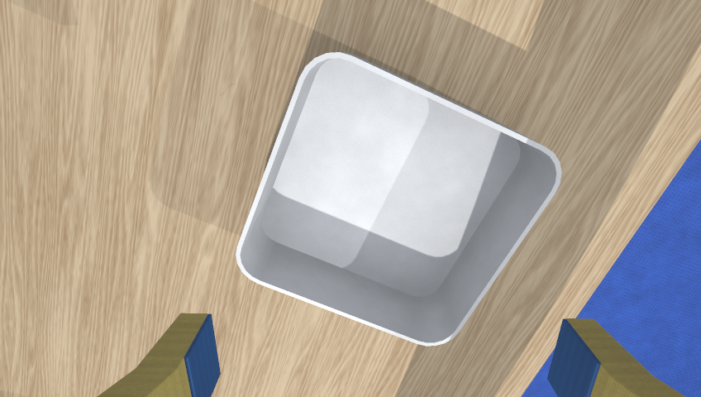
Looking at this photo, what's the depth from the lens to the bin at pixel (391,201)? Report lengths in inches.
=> It's roughly 10.8 inches from the lens.
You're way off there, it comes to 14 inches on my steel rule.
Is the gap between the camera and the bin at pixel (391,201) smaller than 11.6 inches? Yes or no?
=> no
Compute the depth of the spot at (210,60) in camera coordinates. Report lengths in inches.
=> Depth: 12.5 inches.
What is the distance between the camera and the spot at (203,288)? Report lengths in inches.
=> 15.9 inches from the camera.
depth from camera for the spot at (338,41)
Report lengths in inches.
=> The camera is 12.2 inches from the spot at (338,41).
